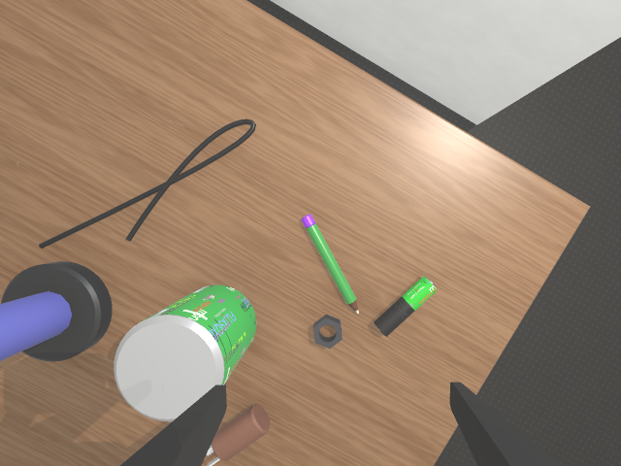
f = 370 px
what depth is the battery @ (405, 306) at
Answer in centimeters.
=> 33.3 centimetres
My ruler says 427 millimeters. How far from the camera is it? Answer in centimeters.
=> 42.7 centimetres
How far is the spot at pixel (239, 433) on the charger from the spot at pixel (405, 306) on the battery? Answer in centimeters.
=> 24.2 centimetres
